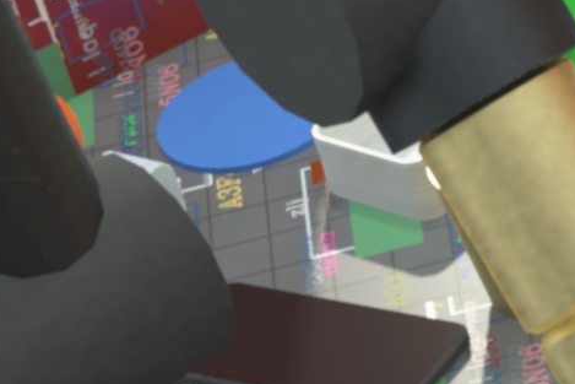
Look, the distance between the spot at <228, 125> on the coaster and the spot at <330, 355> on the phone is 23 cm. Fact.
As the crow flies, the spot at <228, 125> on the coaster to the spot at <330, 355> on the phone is 23 cm.
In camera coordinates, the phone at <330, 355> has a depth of 202 cm.
